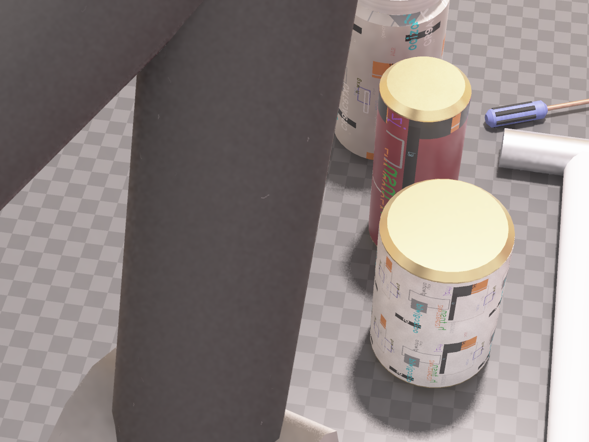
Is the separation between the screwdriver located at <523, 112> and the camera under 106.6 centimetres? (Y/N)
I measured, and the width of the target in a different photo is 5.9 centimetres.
Y

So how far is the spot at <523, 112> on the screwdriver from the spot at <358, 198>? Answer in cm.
13.7 centimetres

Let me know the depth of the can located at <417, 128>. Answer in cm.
71.9 centimetres

